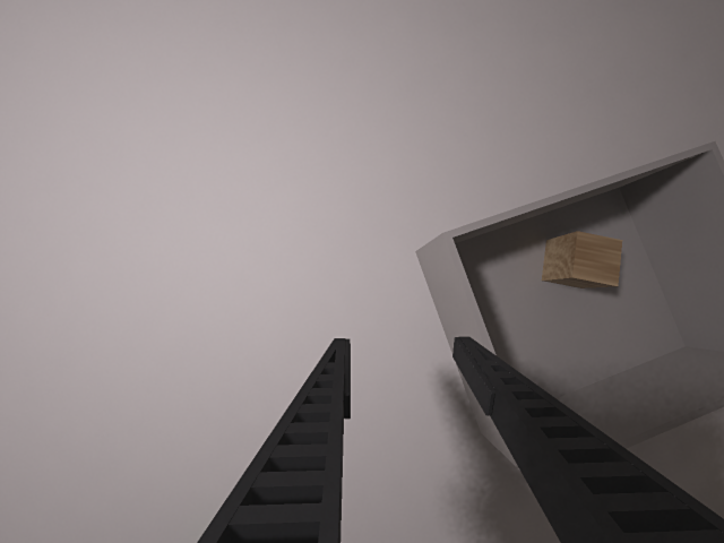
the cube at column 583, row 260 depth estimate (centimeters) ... 23
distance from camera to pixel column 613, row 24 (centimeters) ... 29
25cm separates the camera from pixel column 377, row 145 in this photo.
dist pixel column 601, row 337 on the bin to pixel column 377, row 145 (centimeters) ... 24
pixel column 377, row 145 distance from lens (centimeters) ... 25
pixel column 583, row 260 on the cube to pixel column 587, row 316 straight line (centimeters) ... 6
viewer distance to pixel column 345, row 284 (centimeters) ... 24
